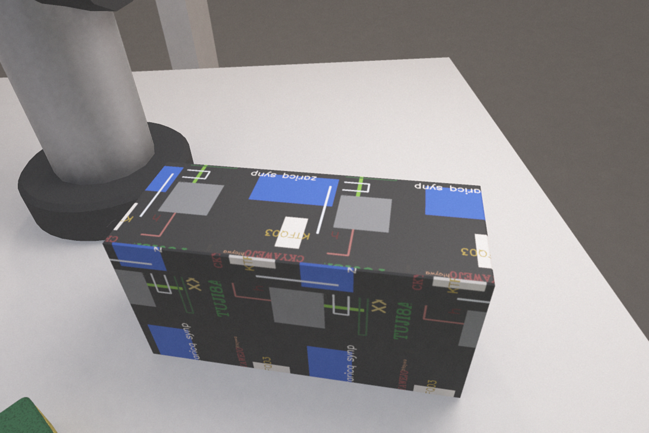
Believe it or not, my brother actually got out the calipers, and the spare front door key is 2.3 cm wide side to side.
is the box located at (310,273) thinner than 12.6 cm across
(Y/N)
Y

